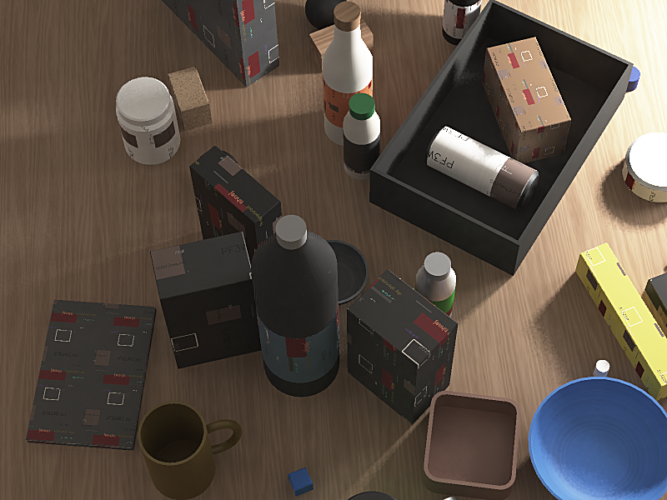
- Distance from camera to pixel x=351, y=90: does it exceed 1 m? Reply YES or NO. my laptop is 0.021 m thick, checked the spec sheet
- YES.
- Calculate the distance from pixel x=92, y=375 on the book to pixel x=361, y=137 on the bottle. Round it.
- 0.4 m.
